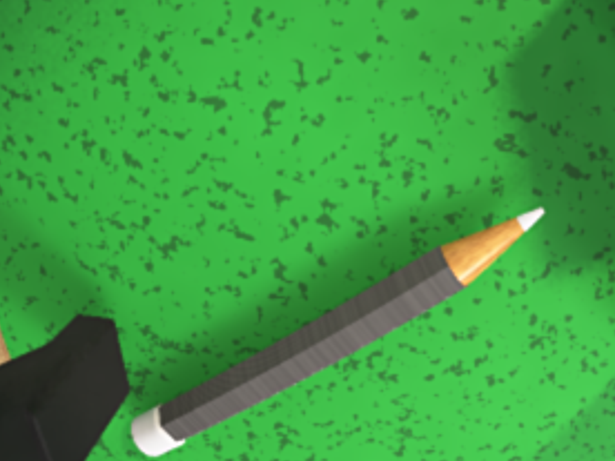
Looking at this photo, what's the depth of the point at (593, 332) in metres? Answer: 0.106
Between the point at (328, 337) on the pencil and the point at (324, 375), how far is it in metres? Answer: 0.017
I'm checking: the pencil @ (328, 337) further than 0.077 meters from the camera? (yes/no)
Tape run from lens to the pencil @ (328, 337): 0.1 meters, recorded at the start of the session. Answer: Yes
